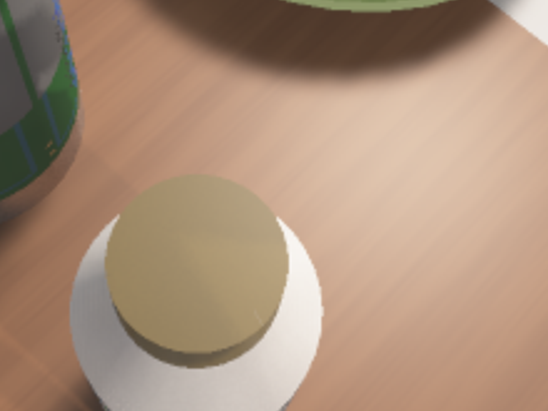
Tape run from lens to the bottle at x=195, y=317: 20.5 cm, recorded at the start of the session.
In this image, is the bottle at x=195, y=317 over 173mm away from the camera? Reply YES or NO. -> YES
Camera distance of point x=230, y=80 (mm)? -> 375mm
